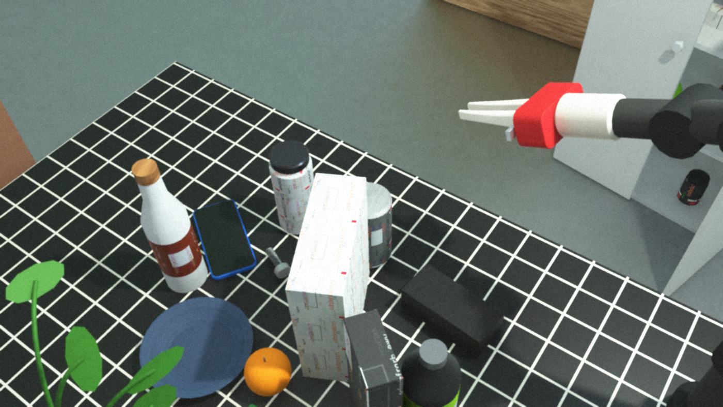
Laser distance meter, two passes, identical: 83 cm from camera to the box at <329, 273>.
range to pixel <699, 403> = 87.6 cm
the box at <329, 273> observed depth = 83 cm
